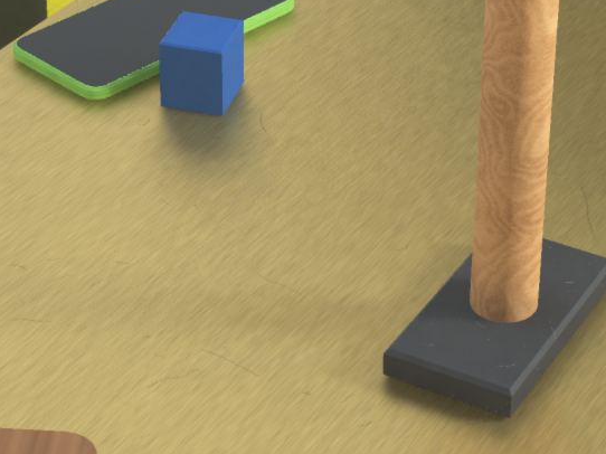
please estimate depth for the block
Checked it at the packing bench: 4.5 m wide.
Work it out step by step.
4.5 m can't be right, so I'll go by the picture.
Real size: about 4.5 cm
Endpoints: (159, 57), (243, 69)
Apparent size = sqrt((243 - 159)^2 + (69 - 57)^2) = 85 px
Focal length: about 2270 px
Distance from the camera = focal length * real size / apparent size = 2270 * 4.5 / 85 = 120.2 cm
